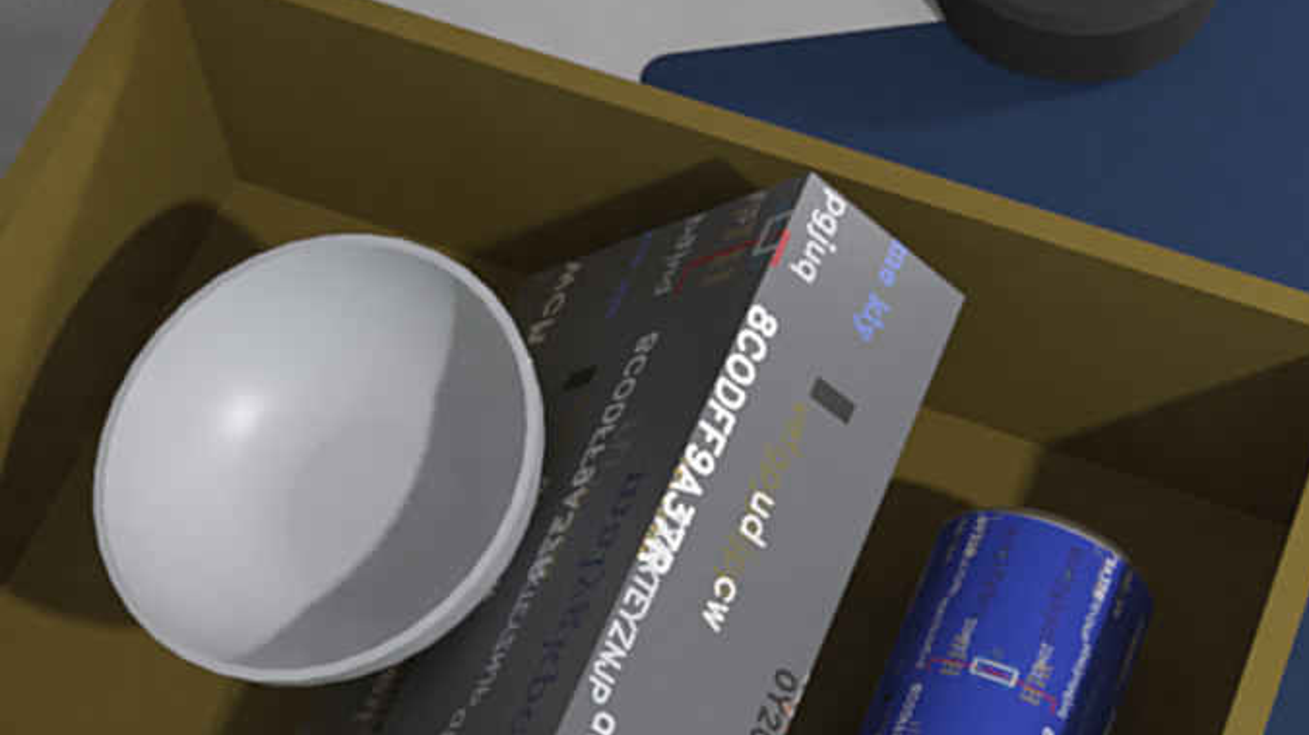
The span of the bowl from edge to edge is 12.7 centimetres.
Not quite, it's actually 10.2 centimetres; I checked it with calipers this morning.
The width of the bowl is 10.2 centimetres.
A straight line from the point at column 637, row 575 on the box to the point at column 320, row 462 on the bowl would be 11.2 centimetres long.
